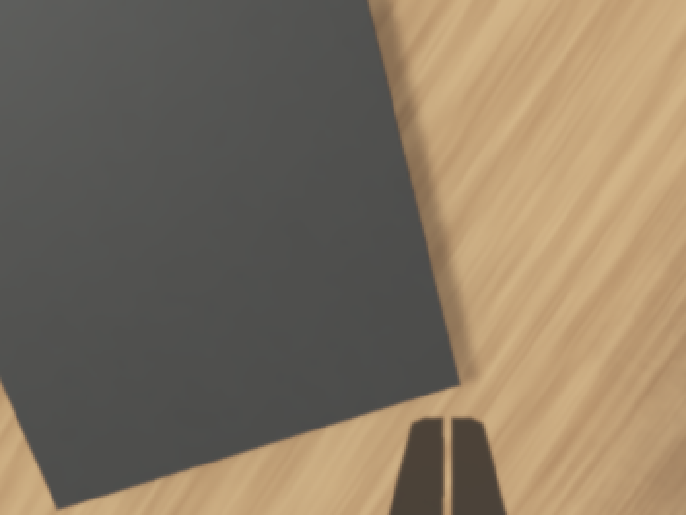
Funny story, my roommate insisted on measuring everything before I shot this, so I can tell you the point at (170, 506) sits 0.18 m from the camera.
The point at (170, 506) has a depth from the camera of 0.18 m.
